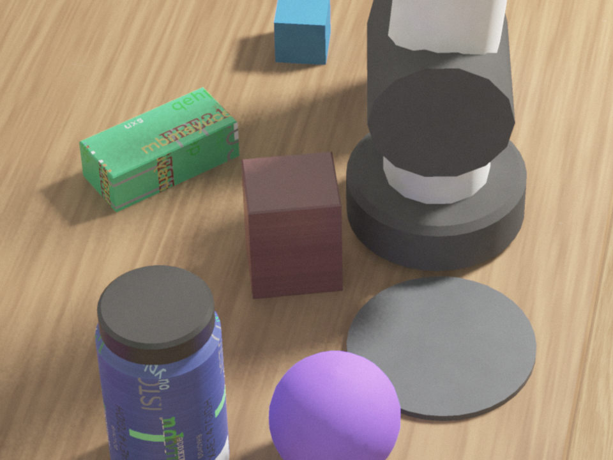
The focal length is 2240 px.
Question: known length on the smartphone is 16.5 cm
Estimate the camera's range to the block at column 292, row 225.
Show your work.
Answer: Actual size ≈ 7.8 cm
Endpoints: (287, 155), (299, 294)
Size in pixels = √((299 - 287)² + (294 - 155)²) = 140 px
Distance = focal length × actual size / size in pixels = 2240 × 7.8 / 140 = 124.8 cm
